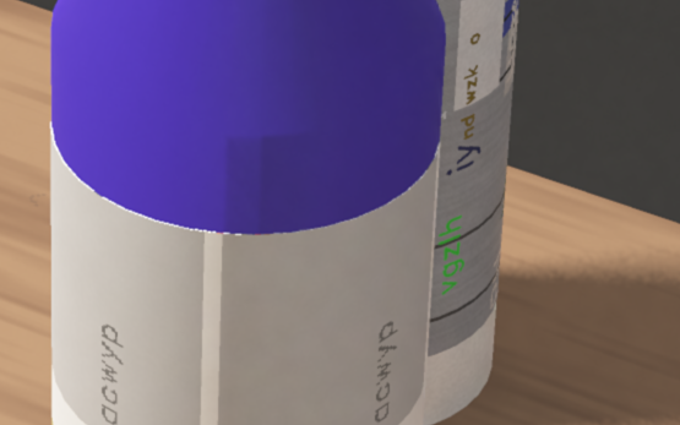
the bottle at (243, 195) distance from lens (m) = 0.537
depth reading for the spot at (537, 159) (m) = 2.183
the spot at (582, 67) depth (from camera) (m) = 2.263
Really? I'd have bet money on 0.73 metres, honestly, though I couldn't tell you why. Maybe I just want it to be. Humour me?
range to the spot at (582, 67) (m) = 2.263
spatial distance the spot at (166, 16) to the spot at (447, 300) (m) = 0.137
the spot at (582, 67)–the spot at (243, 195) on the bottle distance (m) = 1.735
